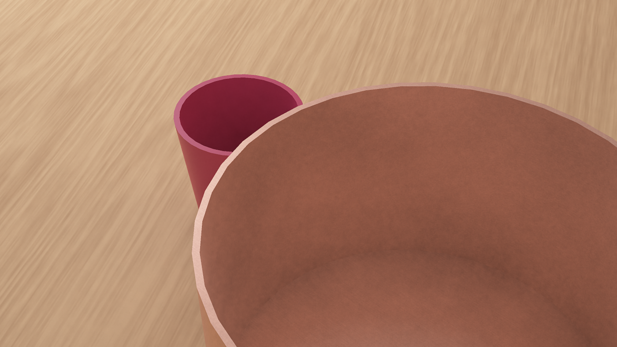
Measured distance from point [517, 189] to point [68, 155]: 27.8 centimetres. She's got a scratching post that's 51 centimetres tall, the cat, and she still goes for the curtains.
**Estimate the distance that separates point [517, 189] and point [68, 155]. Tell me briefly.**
27.8 centimetres, as you mentioned.

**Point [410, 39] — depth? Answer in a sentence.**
The camera is 65.4 centimetres from point [410, 39].

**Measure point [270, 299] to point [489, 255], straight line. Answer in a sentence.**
It comes to 12.1 centimetres.

